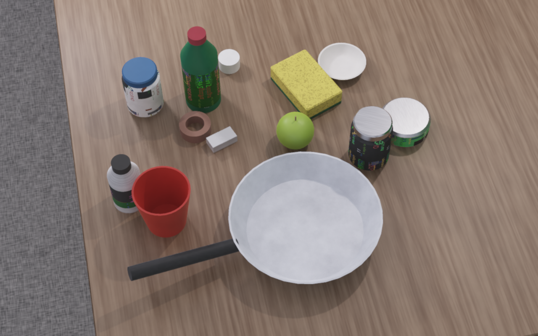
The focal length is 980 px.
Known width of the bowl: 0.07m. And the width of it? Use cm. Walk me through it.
Physical size = 7.0 cm, as given
No estimate is needed, so the answer is 7.0 cm.
